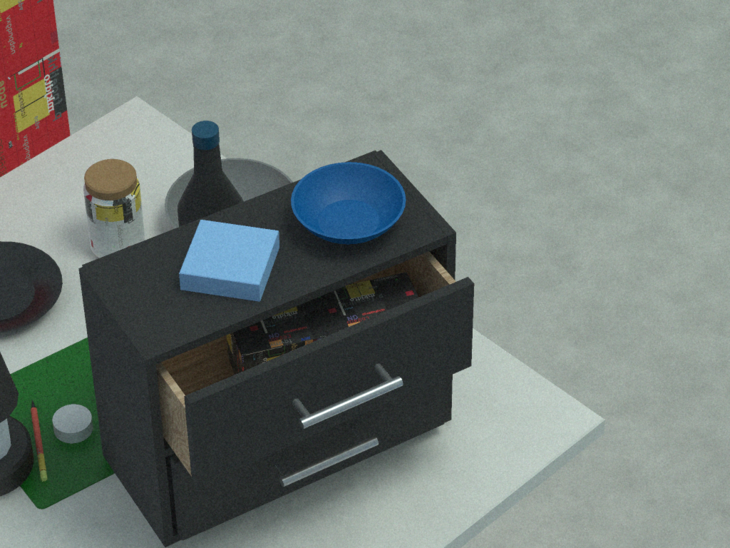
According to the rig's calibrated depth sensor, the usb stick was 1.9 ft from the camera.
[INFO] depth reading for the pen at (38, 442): 8.5 ft
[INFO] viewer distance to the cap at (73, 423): 8.6 ft
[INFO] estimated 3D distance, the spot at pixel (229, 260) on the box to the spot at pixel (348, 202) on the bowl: 0.5 ft
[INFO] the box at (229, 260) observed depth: 7.8 ft
